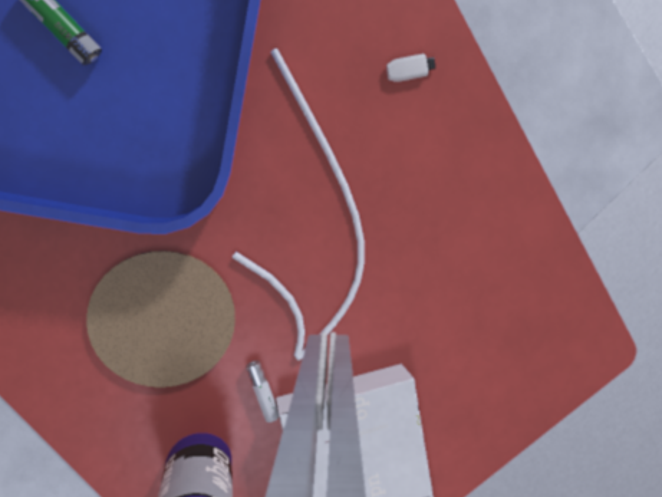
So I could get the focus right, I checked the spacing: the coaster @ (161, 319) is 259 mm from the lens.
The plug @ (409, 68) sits 260 mm from the camera.
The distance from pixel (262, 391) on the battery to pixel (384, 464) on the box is 77 mm.
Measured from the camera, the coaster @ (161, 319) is 259 mm away.
